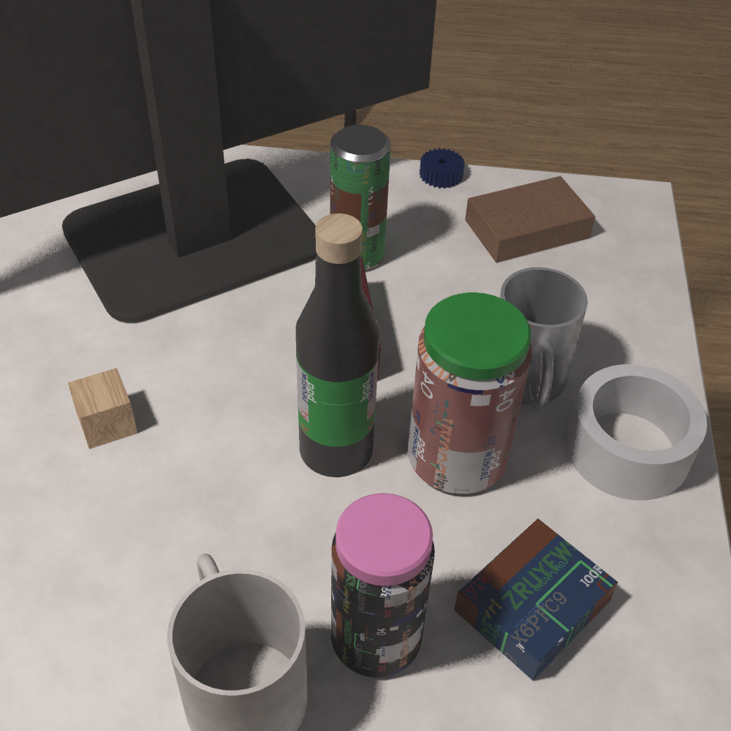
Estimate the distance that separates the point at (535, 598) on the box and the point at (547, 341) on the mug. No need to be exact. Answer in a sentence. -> It's about 20 cm.
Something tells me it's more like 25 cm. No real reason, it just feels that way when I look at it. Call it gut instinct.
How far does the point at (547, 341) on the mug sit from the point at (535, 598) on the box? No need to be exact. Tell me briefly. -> 20 cm
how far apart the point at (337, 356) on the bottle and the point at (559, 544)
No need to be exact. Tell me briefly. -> ~21 cm
